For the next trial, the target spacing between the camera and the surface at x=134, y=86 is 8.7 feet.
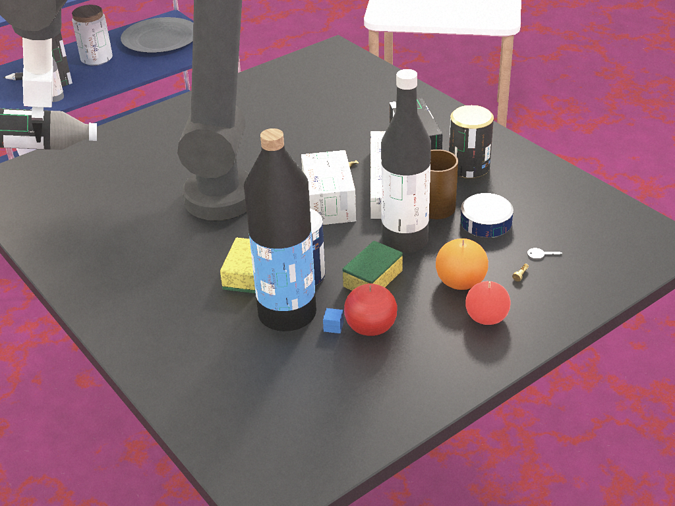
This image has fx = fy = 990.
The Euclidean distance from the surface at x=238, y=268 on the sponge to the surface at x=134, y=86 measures 3.5 feet.
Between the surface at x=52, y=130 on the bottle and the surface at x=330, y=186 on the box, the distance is 1.5 feet.
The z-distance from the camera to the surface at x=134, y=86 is 7.9 feet.
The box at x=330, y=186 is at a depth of 5.3 feet.
